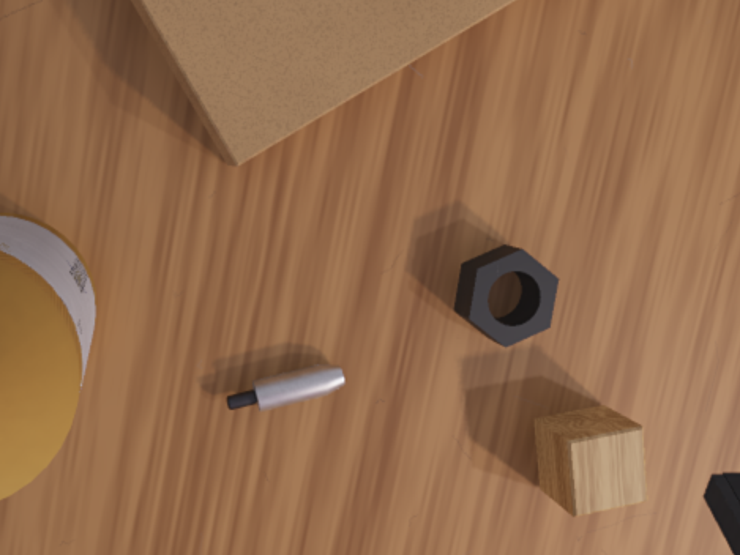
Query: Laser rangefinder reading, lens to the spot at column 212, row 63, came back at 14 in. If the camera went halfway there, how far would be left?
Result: 7 in
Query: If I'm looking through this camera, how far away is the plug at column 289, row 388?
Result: about 16.1 in
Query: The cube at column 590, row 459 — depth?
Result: about 16.8 in
